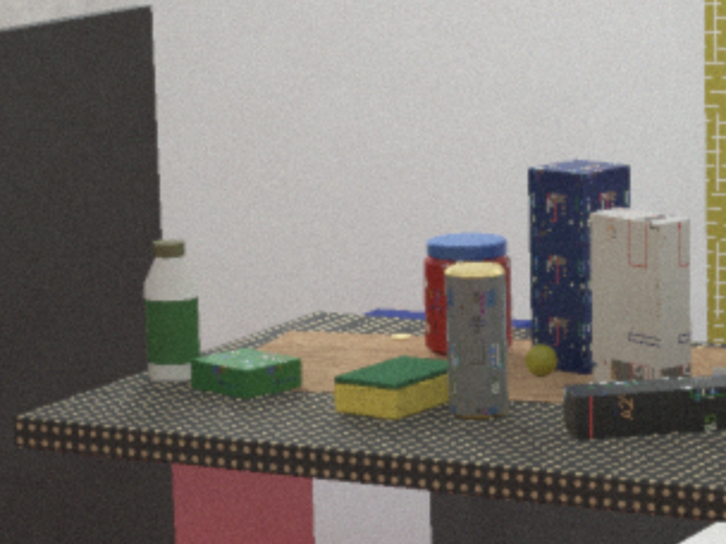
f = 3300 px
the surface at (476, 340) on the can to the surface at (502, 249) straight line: 0.29 m
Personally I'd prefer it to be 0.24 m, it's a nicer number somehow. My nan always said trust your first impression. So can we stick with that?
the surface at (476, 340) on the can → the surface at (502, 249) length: 0.29 m
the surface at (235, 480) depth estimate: 6.25 m
